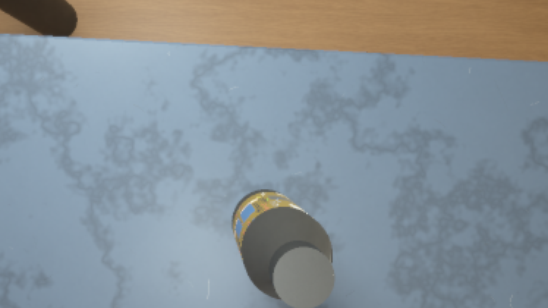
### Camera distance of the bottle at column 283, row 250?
24 centimeters

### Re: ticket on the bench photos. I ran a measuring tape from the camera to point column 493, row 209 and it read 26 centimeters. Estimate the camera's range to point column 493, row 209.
26 centimeters

